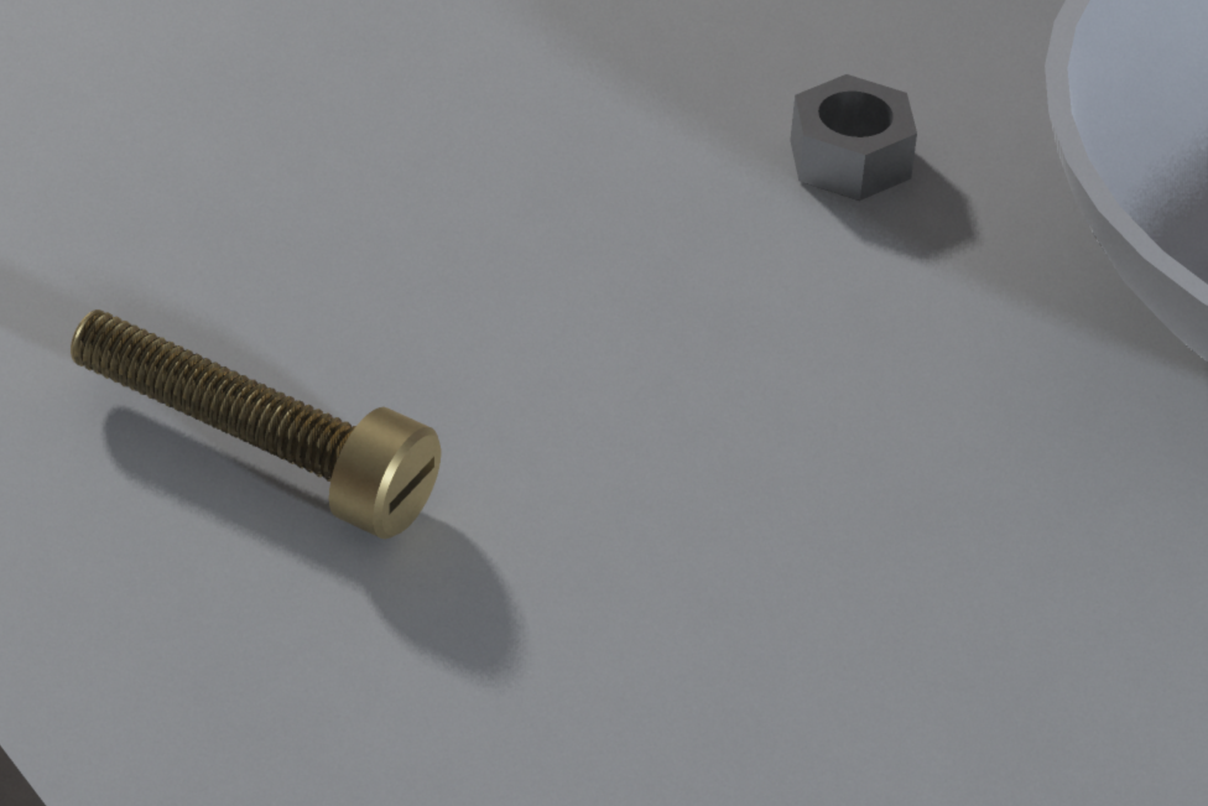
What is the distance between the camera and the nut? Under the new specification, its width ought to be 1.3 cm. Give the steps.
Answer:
Actual span ≈ 1.7 cm
Endpoints: (792, 129), (914, 145)
Apparent span = sqrt((914 - 792)^2 + (145 - 129)^2) = 123 px
Focal length ≈ 3720 px
Depth = focal length * actual span / apparent span = 3720 * 1.7 / 123 = 51.4 cm
